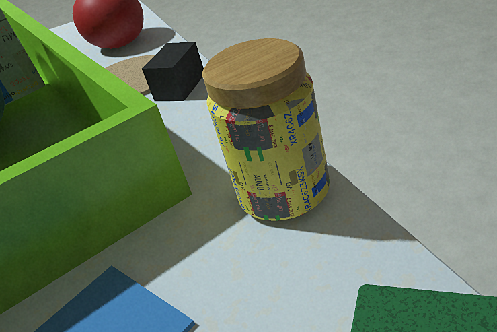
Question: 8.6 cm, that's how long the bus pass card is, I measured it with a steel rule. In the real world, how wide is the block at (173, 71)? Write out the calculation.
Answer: Depth ≈ 47.1 cm
Opposite edges: (146, 80), (202, 63)
Size in the image = √((202 - 146)² + (80 - 63)²) = 59 px
Focal length ≈ 500 px
True size = depth × size in the image / focal length = 47.1 × 59 / 500 = 5.6 cm
